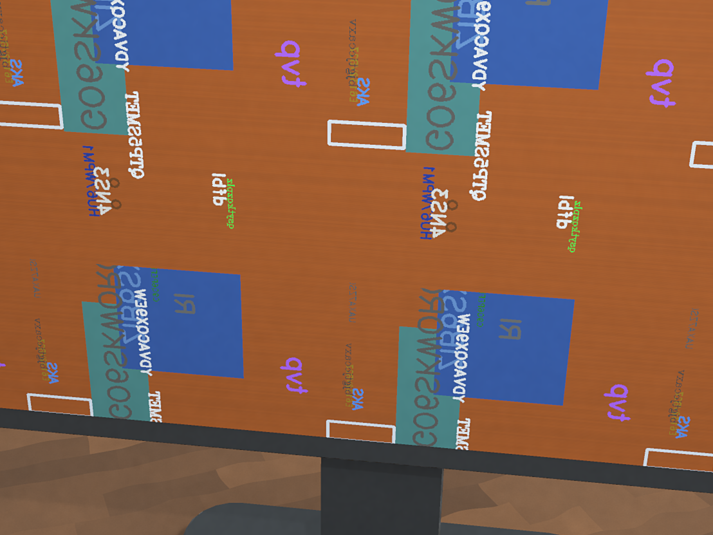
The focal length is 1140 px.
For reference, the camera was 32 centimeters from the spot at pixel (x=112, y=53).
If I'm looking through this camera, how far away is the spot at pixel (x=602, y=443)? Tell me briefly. 35.4 centimeters.
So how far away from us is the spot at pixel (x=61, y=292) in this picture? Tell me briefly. Depth: 35.7 centimeters.
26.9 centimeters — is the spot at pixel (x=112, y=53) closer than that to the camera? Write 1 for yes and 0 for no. 0
